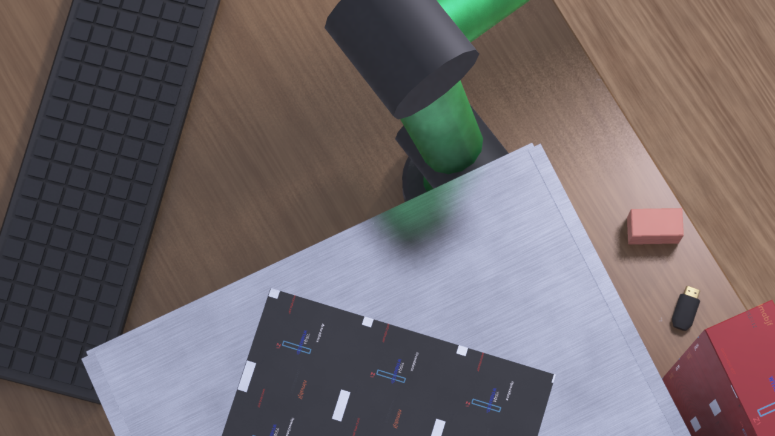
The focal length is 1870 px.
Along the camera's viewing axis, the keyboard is 1.67 m out.
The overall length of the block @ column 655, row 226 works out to 0.05 m.
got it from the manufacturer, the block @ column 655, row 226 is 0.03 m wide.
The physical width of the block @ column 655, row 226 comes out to 0.03 m.
